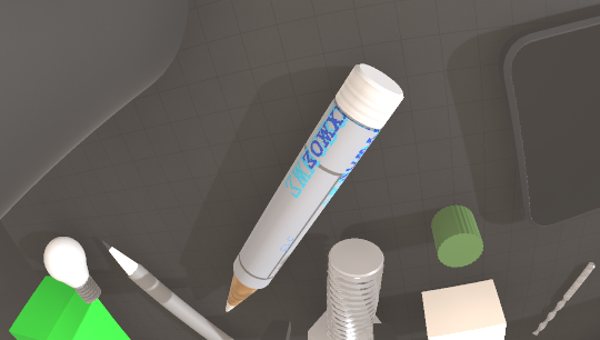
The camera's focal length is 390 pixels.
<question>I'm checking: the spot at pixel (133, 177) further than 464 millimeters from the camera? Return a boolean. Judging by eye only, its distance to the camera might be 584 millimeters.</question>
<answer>false</answer>
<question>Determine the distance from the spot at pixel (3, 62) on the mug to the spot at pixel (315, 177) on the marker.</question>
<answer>about 87 millimeters</answer>
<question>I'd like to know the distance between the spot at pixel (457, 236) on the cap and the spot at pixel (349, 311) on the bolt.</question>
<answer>about 47 millimeters</answer>
